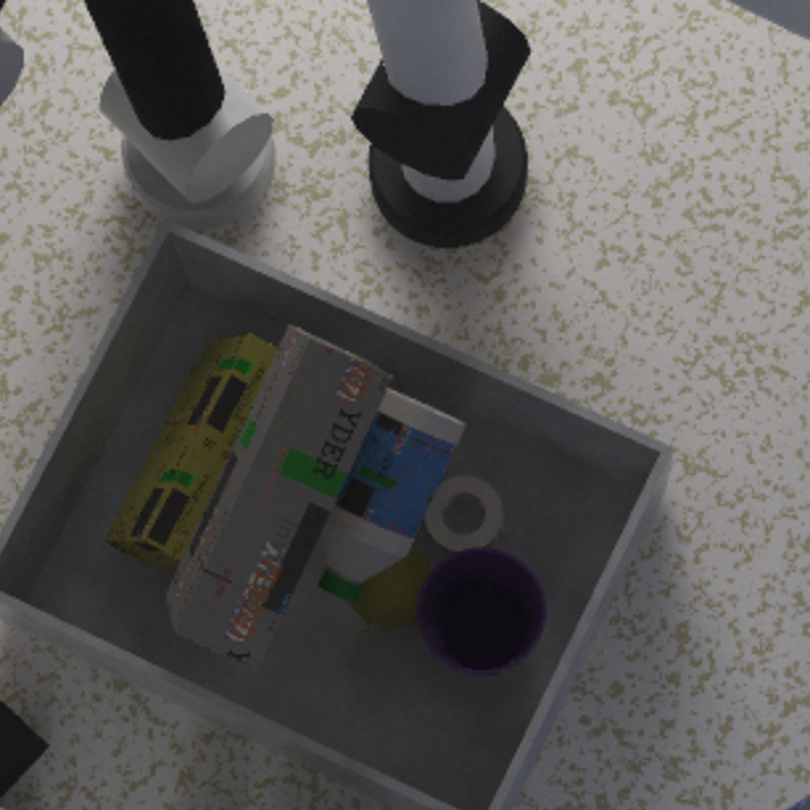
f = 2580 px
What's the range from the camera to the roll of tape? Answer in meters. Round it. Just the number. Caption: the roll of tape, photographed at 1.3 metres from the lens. 1.3
